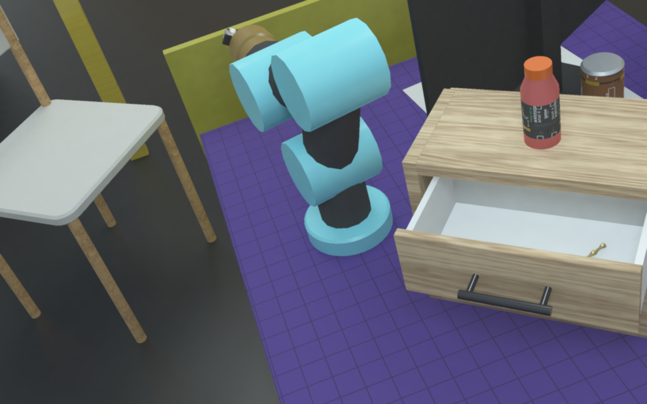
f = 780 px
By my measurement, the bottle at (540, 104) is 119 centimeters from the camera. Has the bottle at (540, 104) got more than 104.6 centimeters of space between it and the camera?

yes

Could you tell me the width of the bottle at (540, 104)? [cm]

5.7 centimeters wide.

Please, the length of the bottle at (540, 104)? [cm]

It's 14.9 centimeters long.

